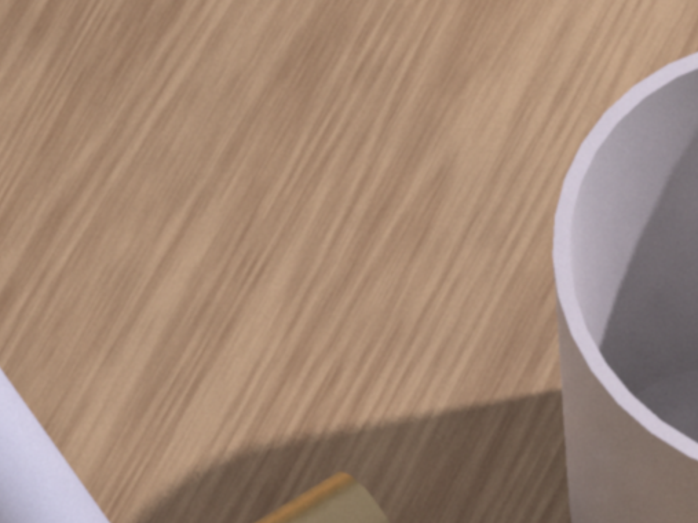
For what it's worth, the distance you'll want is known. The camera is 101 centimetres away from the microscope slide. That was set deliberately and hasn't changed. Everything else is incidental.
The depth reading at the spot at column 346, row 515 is 97 centimetres.
